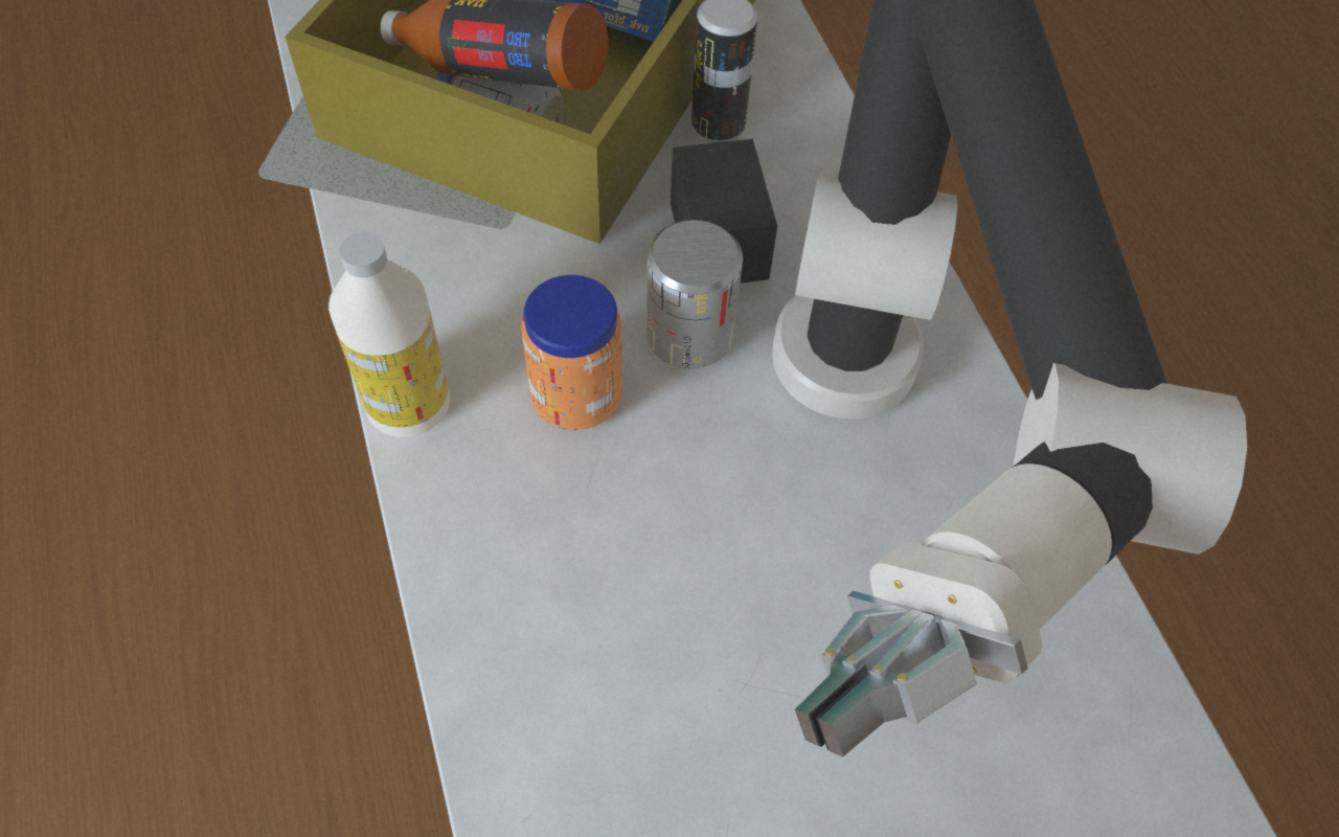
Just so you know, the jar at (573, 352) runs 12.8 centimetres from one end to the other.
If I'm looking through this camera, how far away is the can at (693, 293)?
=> It's 91.5 centimetres away.
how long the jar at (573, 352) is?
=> It's 12.8 centimetres long.
